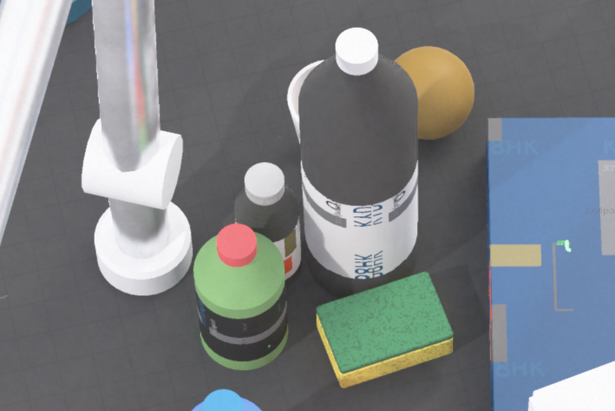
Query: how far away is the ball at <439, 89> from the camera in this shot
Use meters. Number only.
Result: 2.75
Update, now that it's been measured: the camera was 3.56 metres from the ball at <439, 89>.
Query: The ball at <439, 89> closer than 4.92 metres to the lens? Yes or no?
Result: yes
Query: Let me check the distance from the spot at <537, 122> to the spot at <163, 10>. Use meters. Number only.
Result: 0.44
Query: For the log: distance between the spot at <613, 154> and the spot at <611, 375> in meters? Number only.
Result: 0.51
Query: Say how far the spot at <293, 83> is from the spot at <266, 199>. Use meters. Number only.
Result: 0.18
